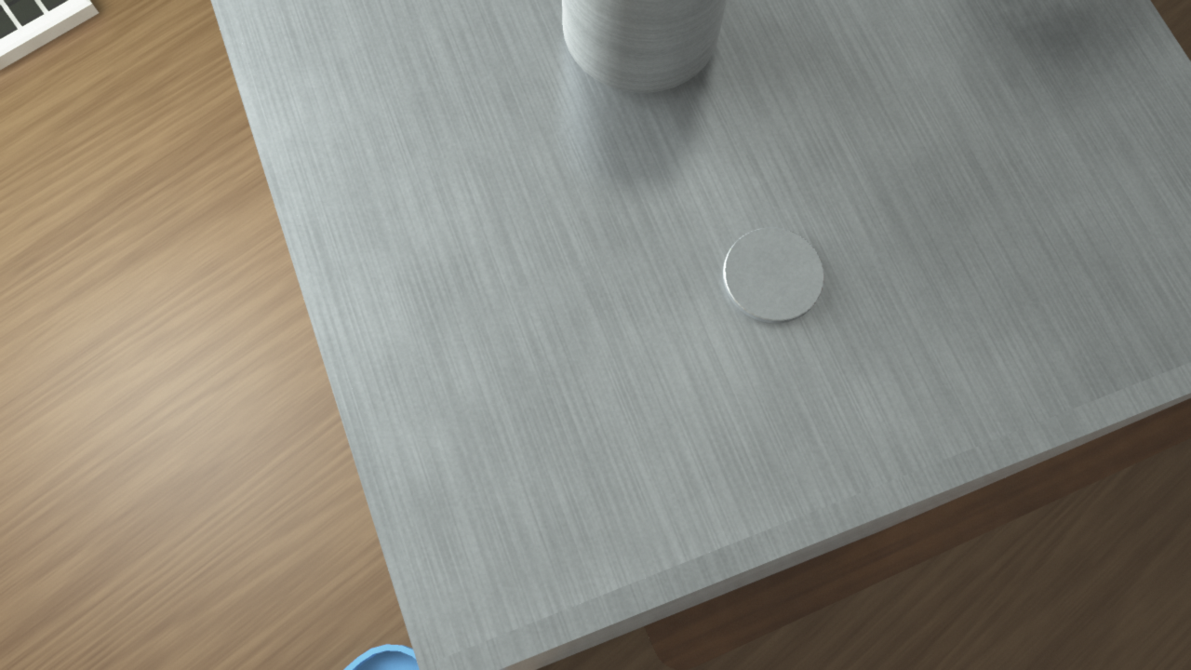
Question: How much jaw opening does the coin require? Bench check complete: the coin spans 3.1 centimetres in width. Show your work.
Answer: Actual span ≈ 3.1 cm (from the question)
There's nothing to calculate: the width is 3.1 cm.
